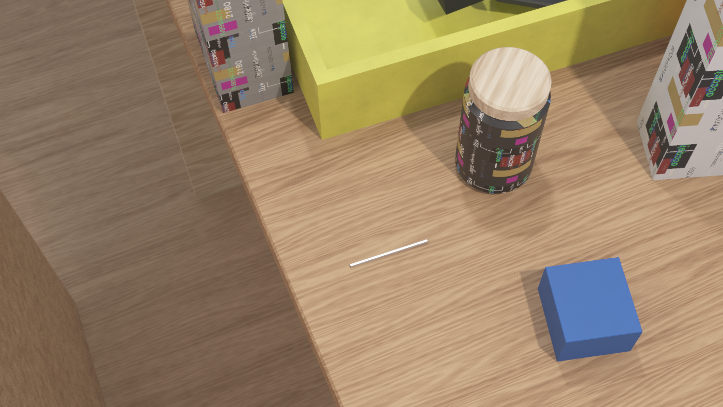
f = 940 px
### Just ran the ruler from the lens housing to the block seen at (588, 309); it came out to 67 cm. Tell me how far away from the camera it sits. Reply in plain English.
From what you told me, 67 cm.

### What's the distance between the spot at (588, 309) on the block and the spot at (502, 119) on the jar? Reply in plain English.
It comes to 14.8 cm.

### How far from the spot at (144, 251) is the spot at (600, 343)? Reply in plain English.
I get 127.7 cm.

